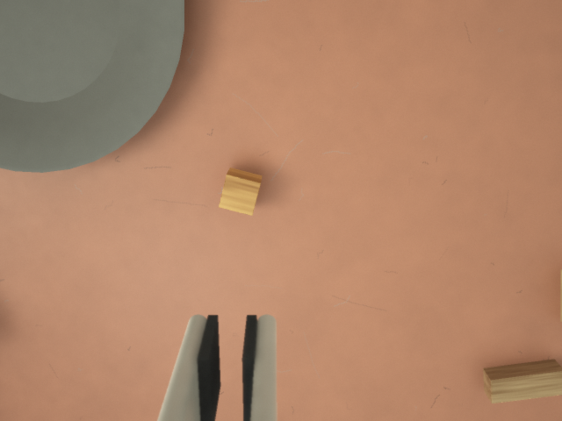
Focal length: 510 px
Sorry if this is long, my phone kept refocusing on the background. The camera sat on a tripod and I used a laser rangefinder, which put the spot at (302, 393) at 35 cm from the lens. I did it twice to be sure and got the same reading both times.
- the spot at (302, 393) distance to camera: 35 cm
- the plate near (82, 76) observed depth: 28.9 cm
